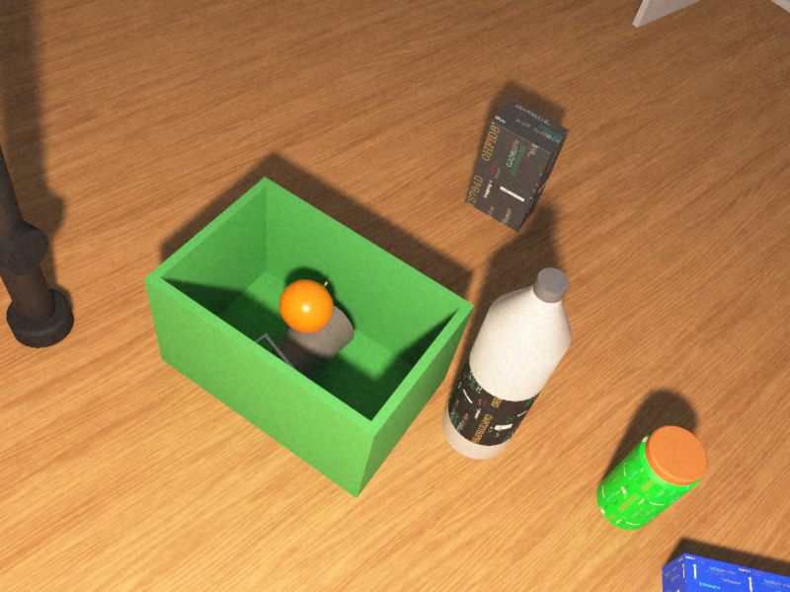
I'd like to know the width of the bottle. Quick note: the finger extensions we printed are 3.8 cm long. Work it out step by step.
Depth ≈ 76.8 cm
Endpoints: (474, 343), (547, 380)
Apparent size = √((547 - 474)² + (380 - 343)²) = 82 px
Focal length ≈ 740 px
Actual size = depth × apparent size / focal length = 76.8 × 82 / 740 = 8.5 cm
